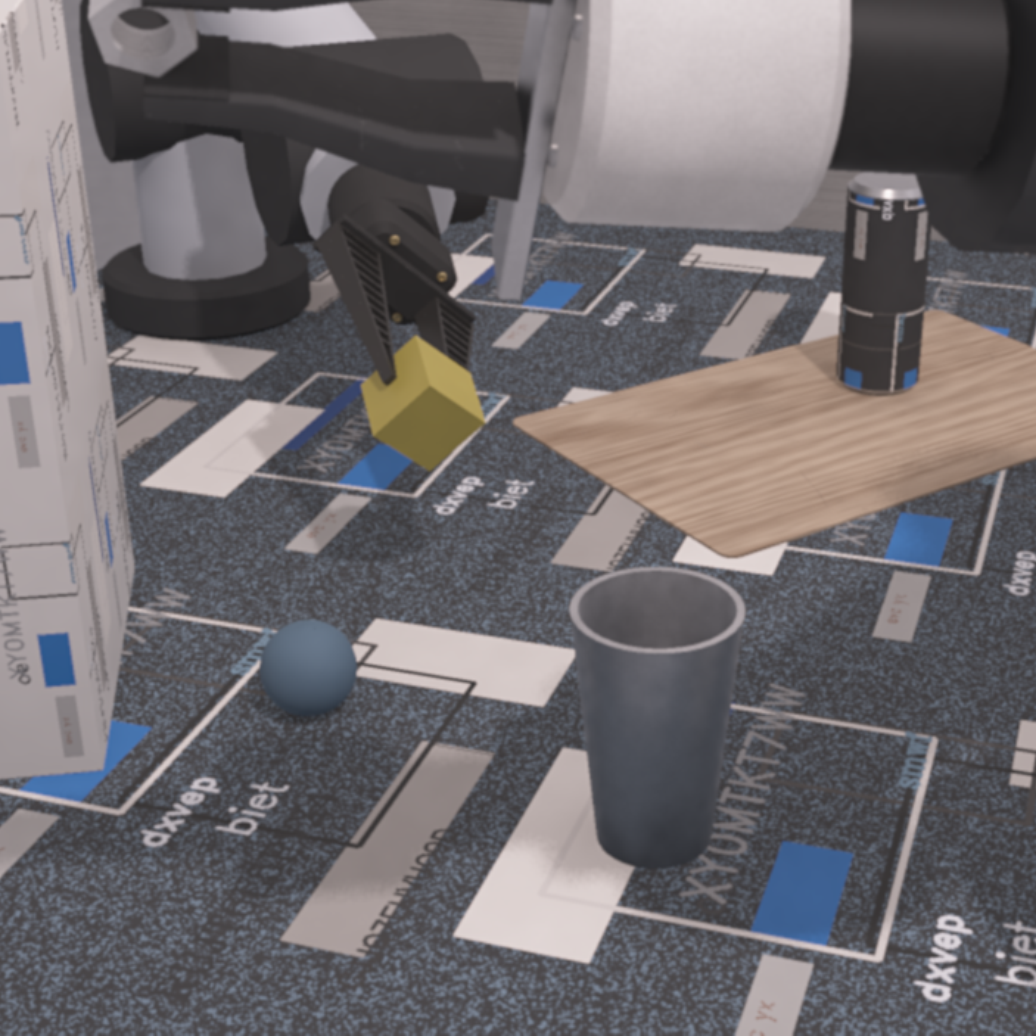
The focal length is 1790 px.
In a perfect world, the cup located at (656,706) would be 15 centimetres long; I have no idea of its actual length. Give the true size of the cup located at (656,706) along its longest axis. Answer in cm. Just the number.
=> 11.6
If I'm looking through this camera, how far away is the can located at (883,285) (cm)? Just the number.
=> 110.2
